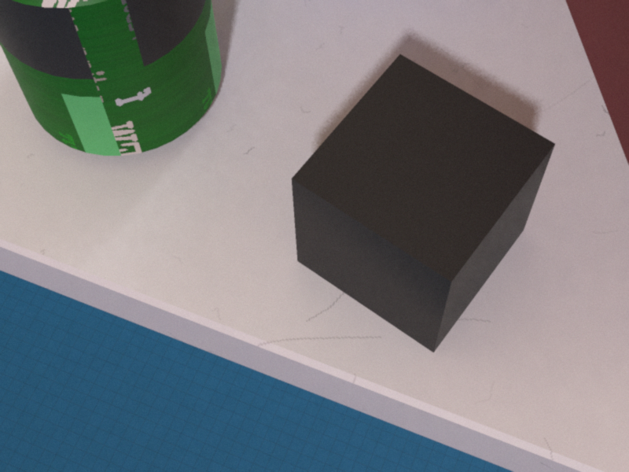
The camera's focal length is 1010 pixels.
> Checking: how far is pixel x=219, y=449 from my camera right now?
127.1 centimeters.
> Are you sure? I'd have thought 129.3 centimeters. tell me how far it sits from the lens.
127.1 centimeters.
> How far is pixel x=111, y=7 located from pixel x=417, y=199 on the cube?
10.2 centimeters.
